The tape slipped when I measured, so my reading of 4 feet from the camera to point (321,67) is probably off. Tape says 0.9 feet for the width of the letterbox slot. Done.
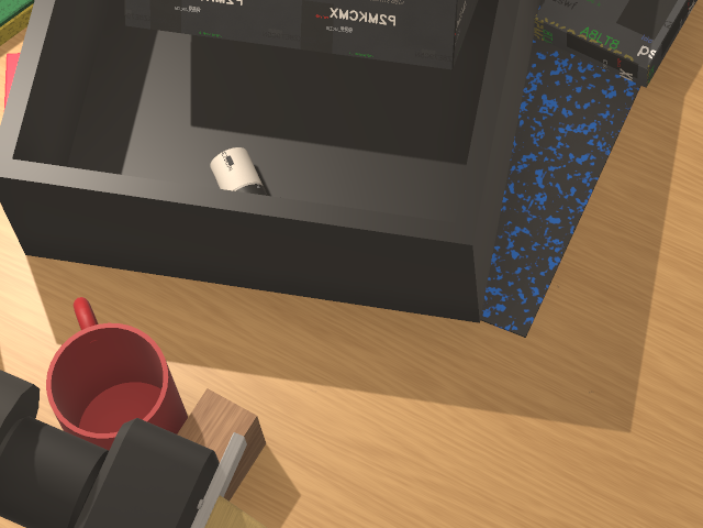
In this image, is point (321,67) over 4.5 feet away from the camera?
Yes
